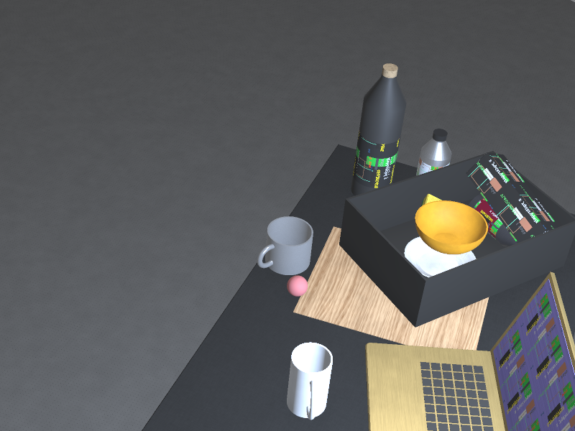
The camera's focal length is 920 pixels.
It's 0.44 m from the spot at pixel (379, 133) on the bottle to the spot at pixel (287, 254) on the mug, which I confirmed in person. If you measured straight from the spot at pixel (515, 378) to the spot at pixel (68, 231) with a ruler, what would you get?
From the spot at pixel (515, 378) to the spot at pixel (68, 231) it is 2.7 m.

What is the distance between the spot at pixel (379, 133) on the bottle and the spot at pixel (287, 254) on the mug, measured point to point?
Measured in 3D, the distance from the spot at pixel (379, 133) on the bottle to the spot at pixel (287, 254) on the mug is 0.44 m.

